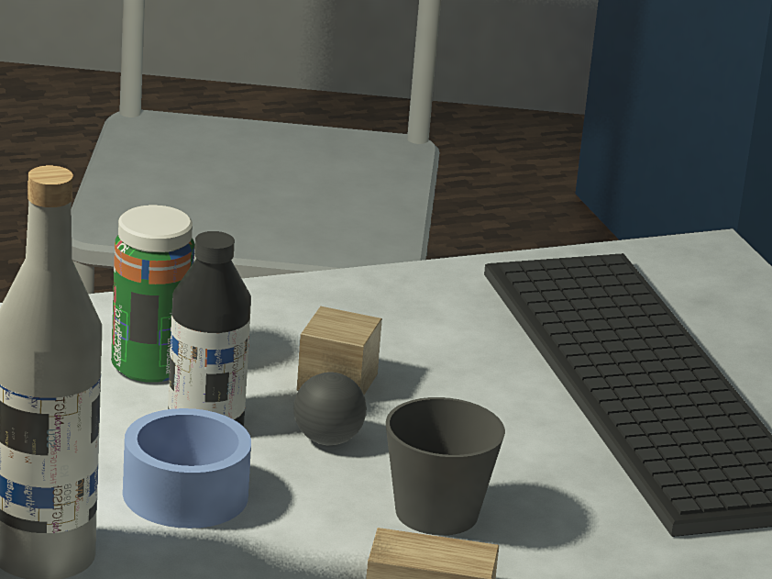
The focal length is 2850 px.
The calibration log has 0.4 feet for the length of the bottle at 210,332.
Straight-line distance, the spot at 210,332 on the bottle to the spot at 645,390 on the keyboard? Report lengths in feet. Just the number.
1.1

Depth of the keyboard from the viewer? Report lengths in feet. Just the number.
6.6

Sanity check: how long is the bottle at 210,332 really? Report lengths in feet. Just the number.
0.4

